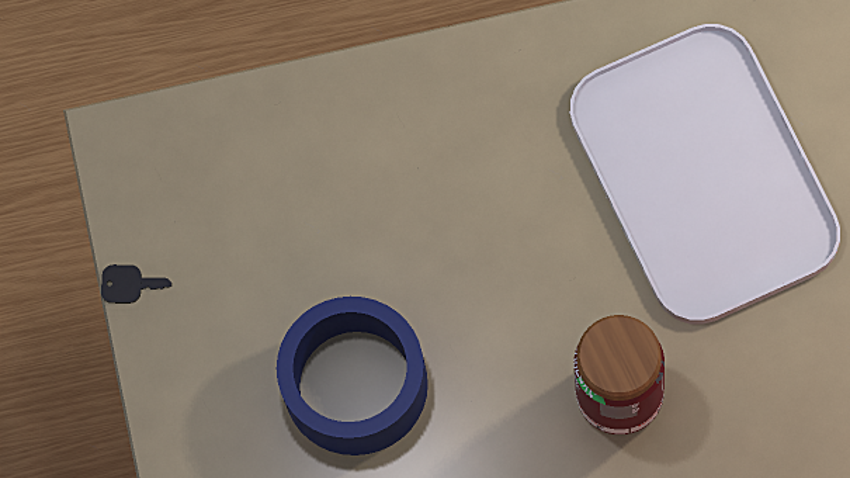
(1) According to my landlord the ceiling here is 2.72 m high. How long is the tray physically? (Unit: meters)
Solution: 0.2 m
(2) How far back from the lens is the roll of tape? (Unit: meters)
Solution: 2.28 m
